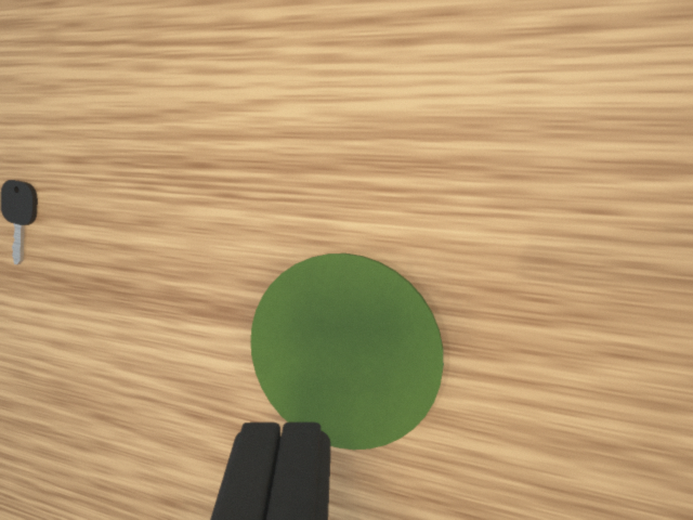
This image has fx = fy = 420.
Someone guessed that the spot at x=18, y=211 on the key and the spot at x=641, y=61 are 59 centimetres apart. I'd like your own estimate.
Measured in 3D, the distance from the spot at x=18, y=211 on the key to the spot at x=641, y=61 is 32.5 centimetres.
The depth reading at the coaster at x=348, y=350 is 19.9 centimetres.
